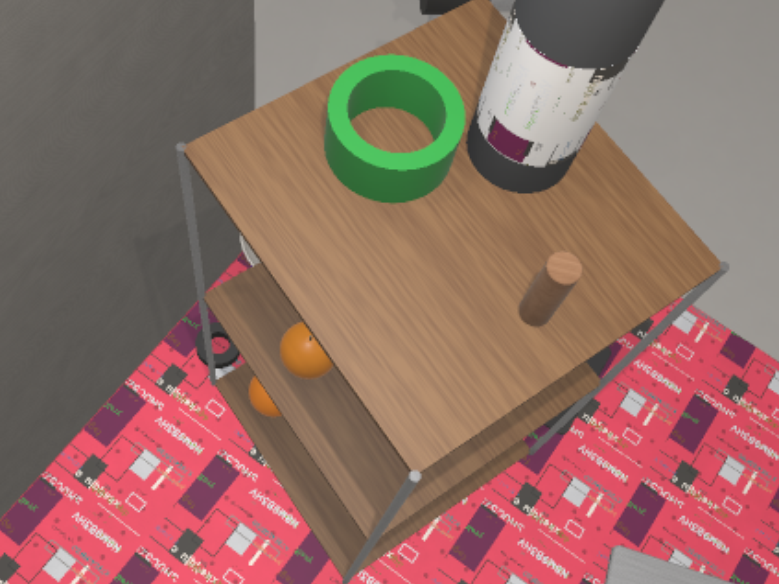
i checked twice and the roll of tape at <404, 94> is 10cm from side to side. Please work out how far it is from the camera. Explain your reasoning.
Actual size ≈ 10.0 cm (given)
Endpoints: (329, 108), (455, 149)
Size in pixels = sqrt((455 - 329)^2 + (149 - 108)^2) = 133 px
Focal length ≈ 920 px
Distance = focal length * actual size / size in pixels = 920 * 10.0 / 133 = 69.2 cm
